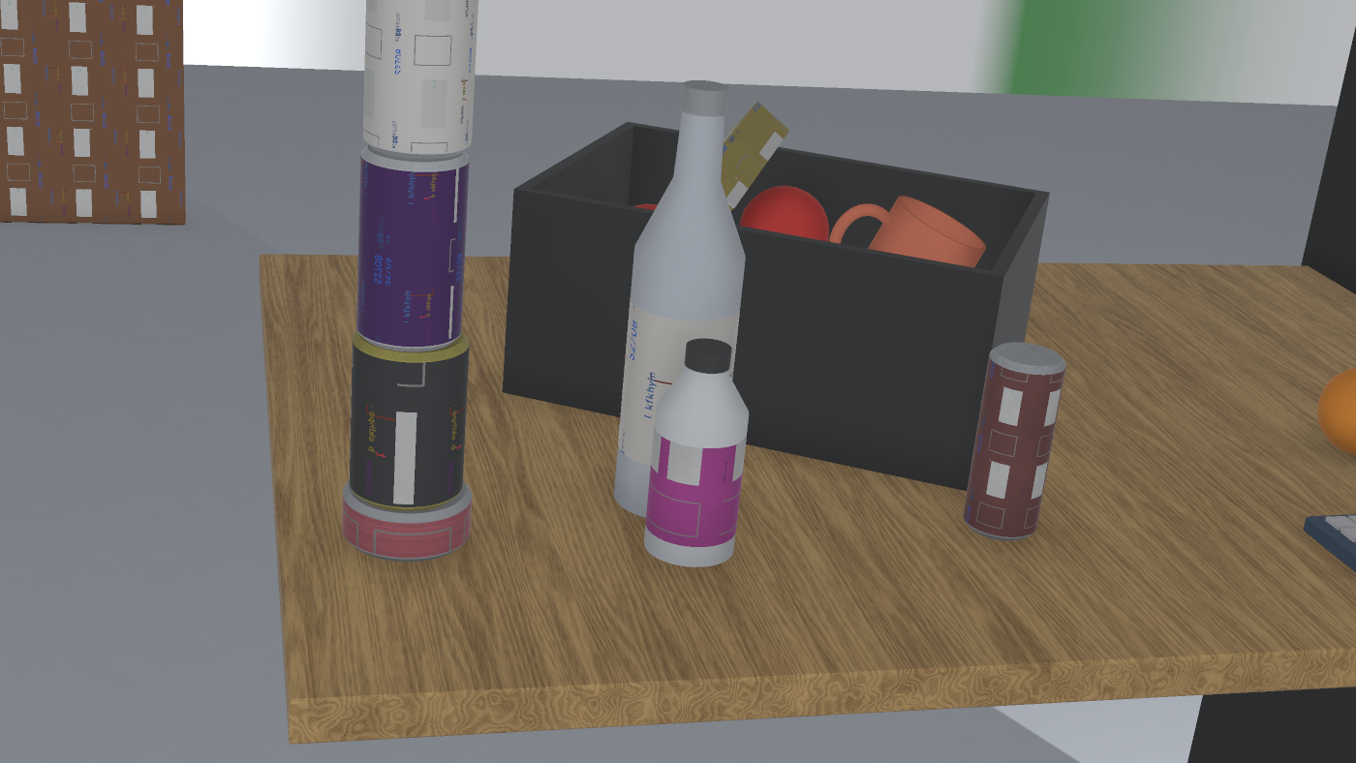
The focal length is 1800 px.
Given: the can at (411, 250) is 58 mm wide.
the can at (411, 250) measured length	109 mm
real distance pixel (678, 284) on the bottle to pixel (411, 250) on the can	173 mm
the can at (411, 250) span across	58 mm
